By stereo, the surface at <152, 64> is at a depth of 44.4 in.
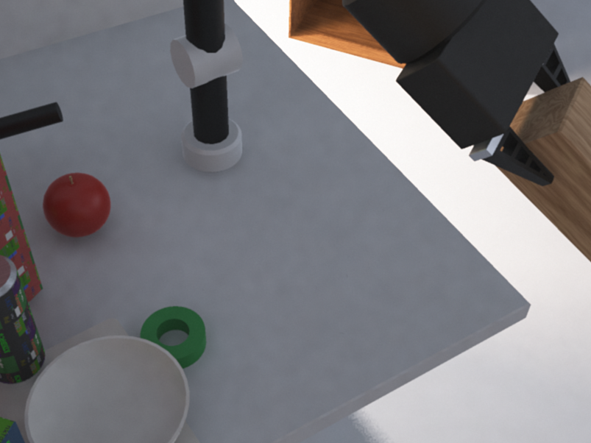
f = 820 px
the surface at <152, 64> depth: 44.4 in.
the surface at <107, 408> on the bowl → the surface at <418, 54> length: 18.8 in.
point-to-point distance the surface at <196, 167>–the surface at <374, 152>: 8.7 in.
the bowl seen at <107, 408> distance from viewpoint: 30 in.
